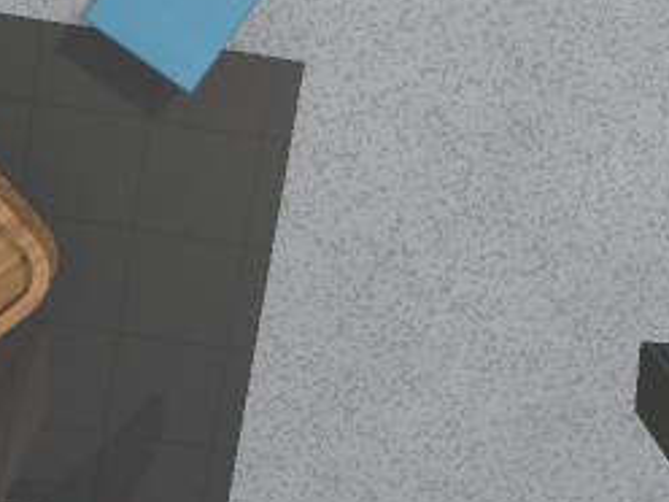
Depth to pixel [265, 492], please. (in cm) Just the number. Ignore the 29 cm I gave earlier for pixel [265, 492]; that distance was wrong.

47.7

